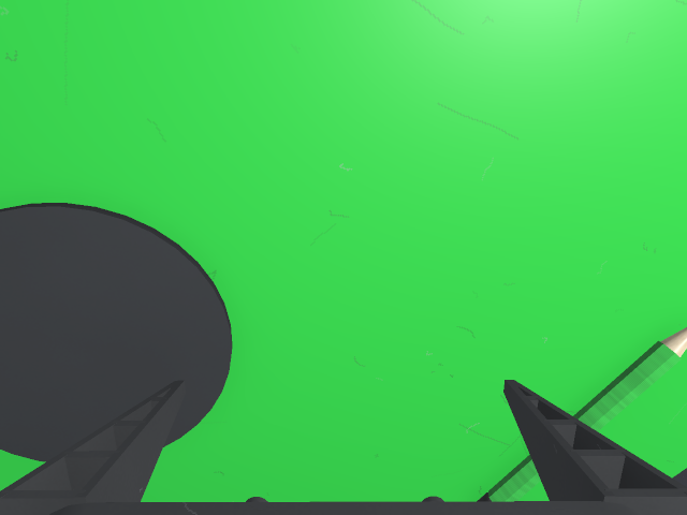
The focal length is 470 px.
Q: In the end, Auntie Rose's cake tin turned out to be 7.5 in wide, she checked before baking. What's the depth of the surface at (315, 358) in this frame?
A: 7 in
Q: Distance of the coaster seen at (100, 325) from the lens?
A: 6.1 in
